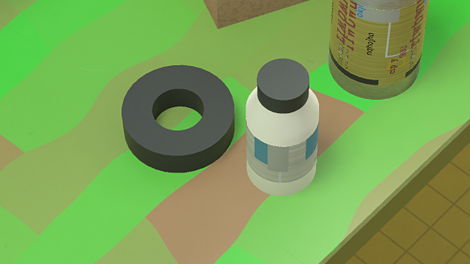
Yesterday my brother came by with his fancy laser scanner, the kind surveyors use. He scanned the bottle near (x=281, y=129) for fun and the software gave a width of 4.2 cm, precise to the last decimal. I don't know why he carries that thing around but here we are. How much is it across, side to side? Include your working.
Physical size: about 4.2 cm, as given
There's nothing to calculate: the width is 4.2 cm.
